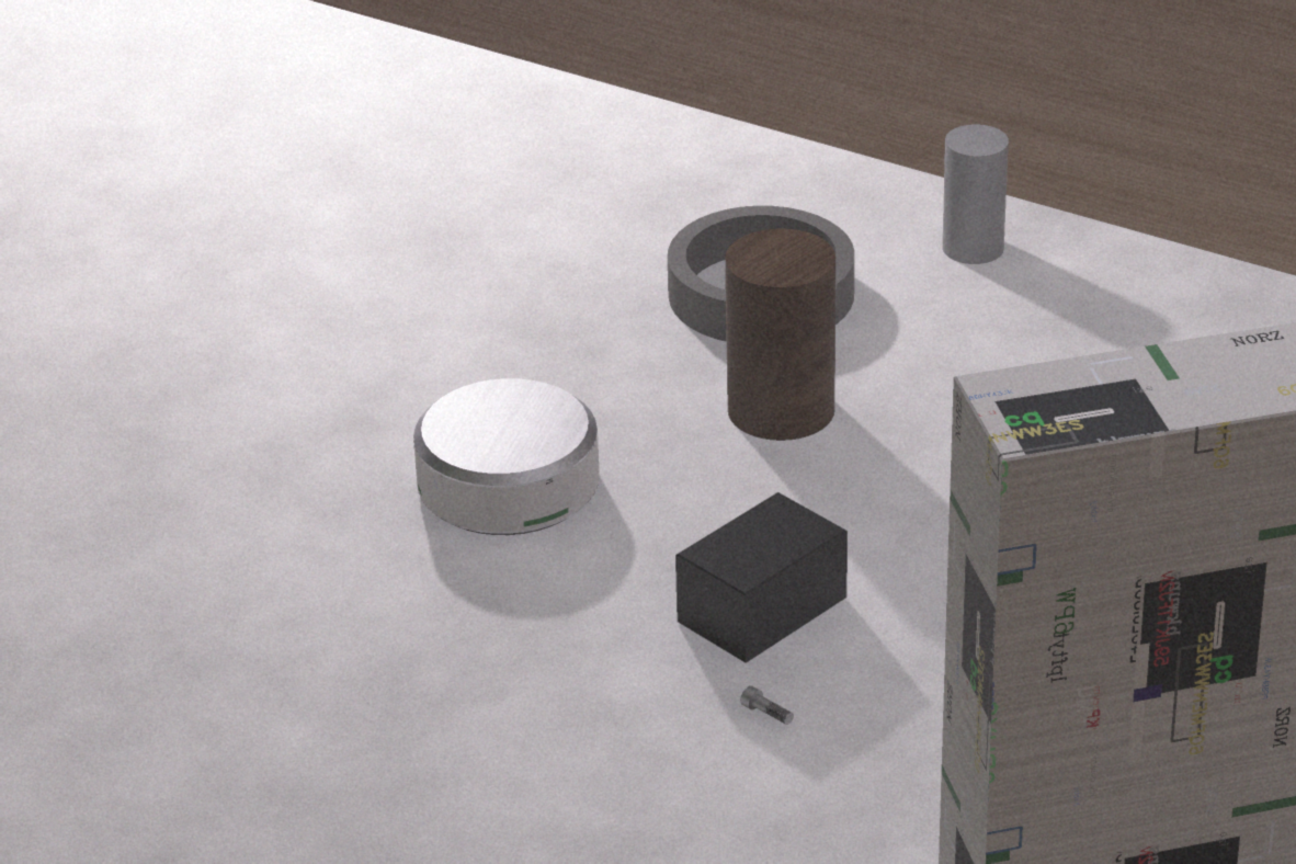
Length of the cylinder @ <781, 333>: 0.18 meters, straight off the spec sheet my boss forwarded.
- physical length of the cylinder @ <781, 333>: 0.18 meters.
